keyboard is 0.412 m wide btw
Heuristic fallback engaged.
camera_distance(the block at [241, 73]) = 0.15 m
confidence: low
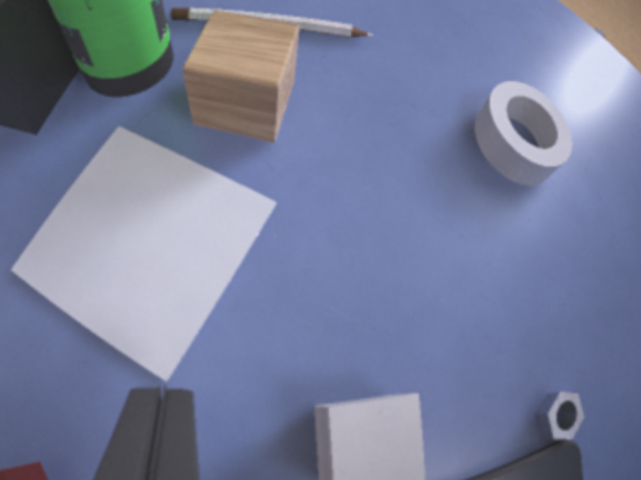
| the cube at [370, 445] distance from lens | 0.121 m. |
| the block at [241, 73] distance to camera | 0.152 m. |
